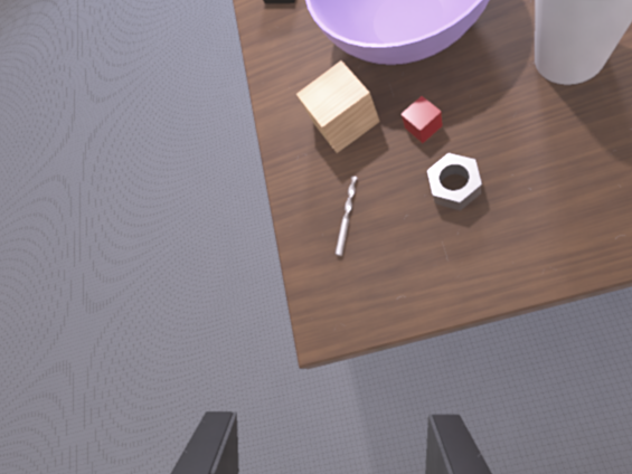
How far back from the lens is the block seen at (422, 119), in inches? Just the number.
14.9
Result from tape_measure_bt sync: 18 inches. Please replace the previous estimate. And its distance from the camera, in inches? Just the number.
18
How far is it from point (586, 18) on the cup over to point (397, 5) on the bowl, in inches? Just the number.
9.7
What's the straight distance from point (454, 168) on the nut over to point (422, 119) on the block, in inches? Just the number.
2.4
